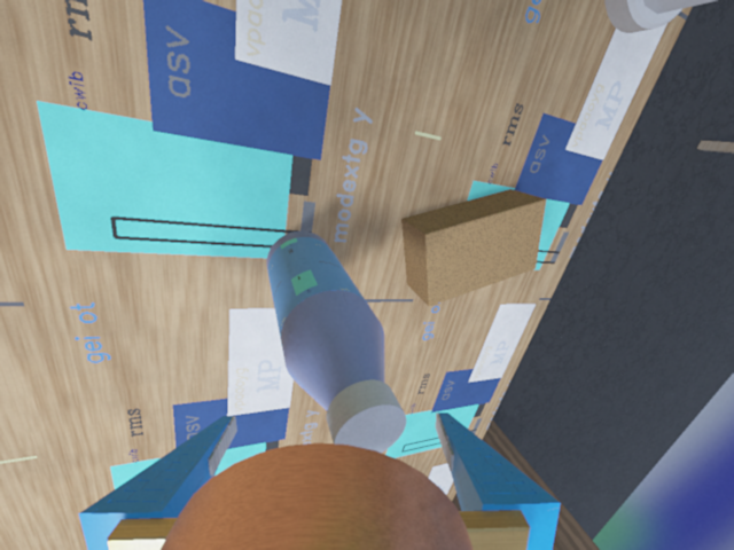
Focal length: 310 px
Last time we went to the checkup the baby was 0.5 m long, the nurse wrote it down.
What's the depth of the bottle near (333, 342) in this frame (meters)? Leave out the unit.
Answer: 0.14
